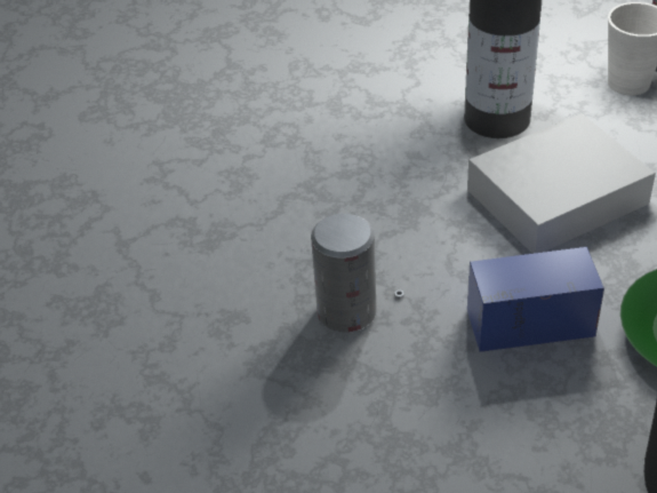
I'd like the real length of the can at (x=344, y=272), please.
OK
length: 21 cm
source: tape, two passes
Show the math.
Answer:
Real size = 21.0 cm (your figure)
Answer: 21.0 cm
